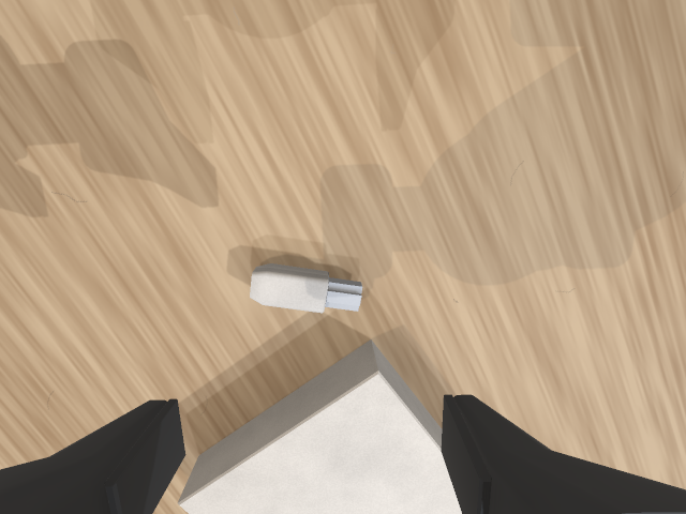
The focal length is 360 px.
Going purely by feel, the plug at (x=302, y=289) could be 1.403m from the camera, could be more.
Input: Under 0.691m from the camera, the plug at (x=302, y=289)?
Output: yes
